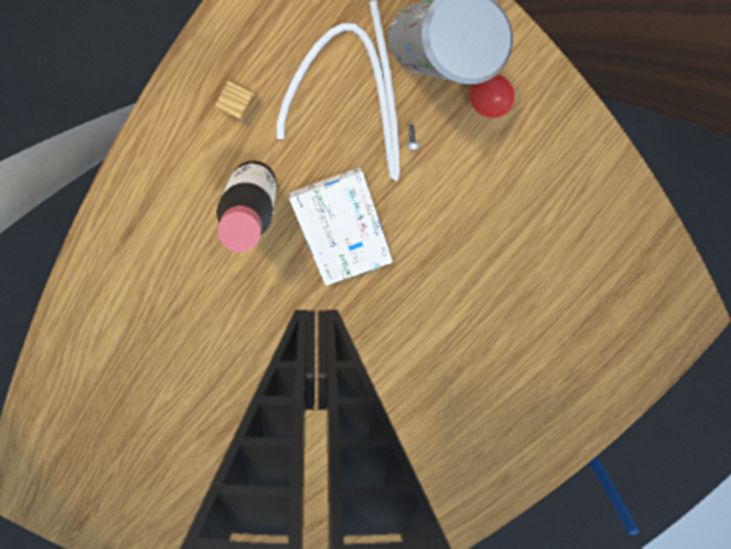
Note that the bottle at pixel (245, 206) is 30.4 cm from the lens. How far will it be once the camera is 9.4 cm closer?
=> It works out to 21 cm.
